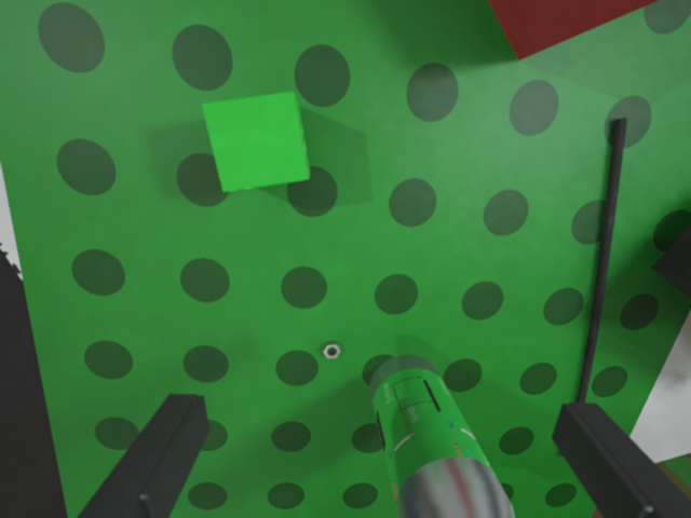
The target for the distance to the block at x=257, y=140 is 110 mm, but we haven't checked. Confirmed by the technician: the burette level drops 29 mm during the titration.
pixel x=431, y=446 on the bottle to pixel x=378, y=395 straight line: 55 mm
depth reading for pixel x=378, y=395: 206 mm
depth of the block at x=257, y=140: 132 mm
